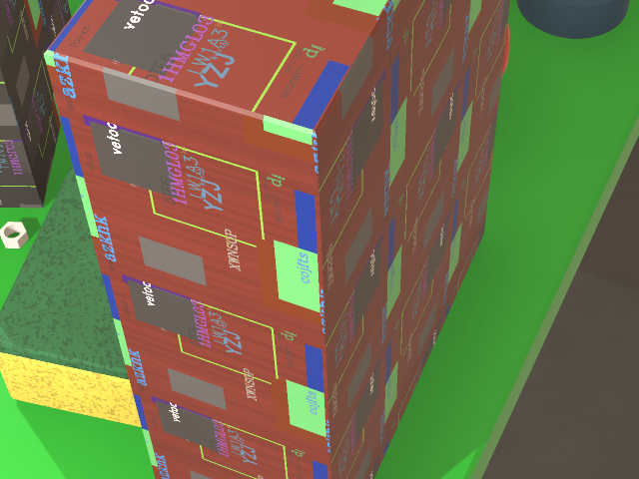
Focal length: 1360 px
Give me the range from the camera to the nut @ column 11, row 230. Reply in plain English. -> The range from the camera to the nut @ column 11, row 230 is 54.1 cm.
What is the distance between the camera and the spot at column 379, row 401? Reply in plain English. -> The range from the camera to the spot at column 379, row 401 is 43.8 cm.
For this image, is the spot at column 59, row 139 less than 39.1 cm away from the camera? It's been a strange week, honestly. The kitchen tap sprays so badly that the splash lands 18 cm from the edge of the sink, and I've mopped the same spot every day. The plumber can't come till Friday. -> no
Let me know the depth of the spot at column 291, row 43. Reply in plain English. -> The distance from the camera to the spot at column 291, row 43 is 29.9 cm.
